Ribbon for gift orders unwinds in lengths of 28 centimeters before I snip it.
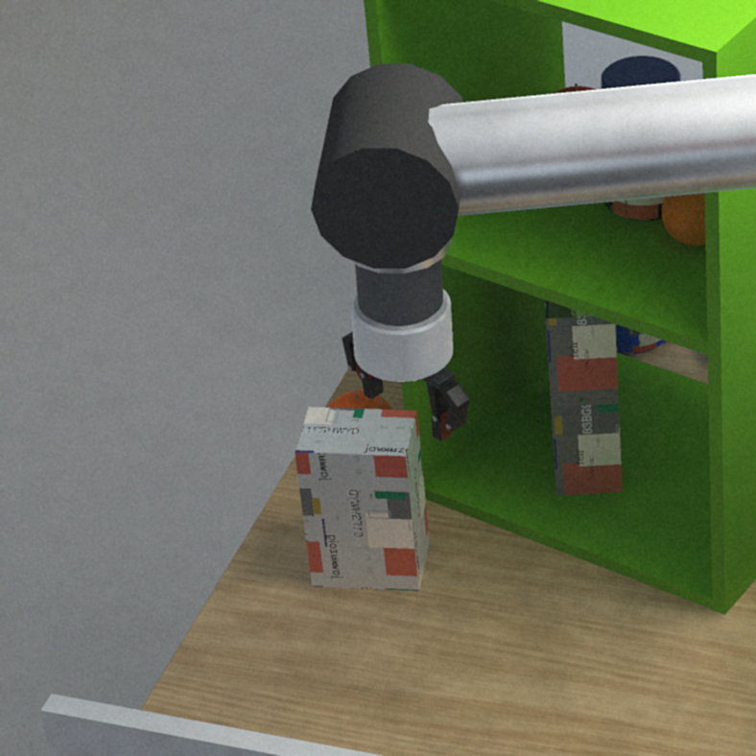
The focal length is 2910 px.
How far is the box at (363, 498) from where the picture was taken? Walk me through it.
Real size ≈ 16.9 cm
Endpoints: (353, 408), (370, 588)
Size in pixels = √((370 − 353)² + (588 − 408)²) = 181 px
Depth = focal length × real size ÷ size in pixels = 2910 × 16.9 ÷ 181 = 271.7 cm
